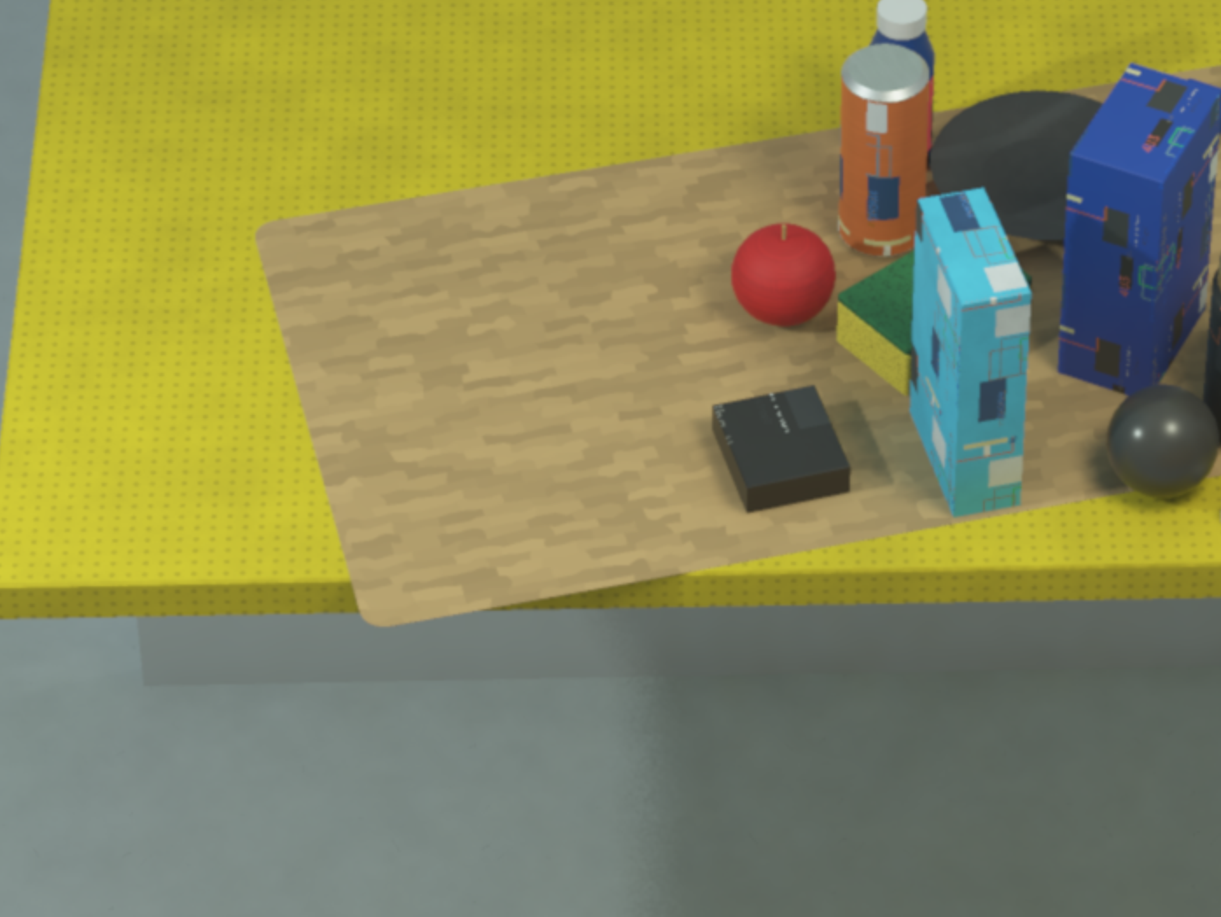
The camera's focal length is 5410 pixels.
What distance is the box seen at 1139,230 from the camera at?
3.16 meters
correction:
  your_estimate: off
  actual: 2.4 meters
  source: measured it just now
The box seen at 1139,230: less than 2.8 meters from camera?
Yep
